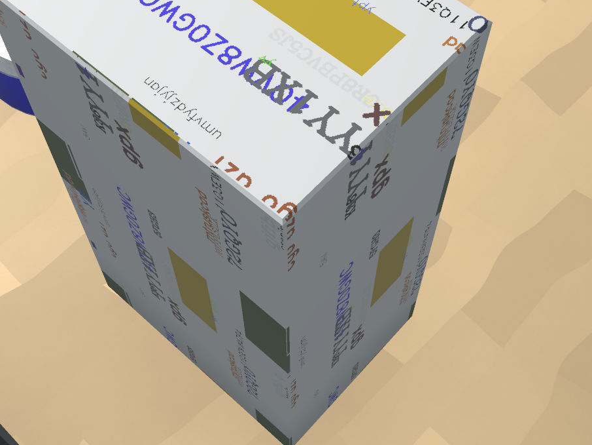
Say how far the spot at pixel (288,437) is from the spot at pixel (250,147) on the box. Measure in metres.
~0.153 m
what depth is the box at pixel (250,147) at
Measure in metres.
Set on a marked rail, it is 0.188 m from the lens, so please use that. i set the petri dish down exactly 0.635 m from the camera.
0.188 m
